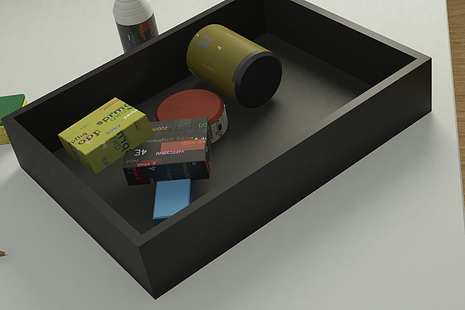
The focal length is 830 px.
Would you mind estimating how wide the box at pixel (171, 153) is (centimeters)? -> Roughly 9.5 centimeters.
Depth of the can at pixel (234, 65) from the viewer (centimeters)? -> I'd say 99.4 centimeters.
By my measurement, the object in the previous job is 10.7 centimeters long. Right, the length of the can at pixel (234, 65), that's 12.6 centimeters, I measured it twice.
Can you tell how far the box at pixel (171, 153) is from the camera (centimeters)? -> The depth is 90.8 centimeters.
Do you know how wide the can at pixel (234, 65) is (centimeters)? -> 7.2 centimeters
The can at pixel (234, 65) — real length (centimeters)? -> No need to estimate: it's 12.6 centimeters.
